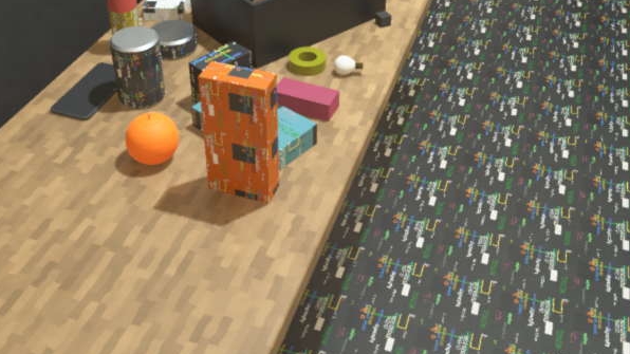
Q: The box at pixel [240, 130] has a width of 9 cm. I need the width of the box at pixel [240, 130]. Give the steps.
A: Actual size = 9.0 cm, as given
There's nothing to calculate: the width is 9.0 cm.
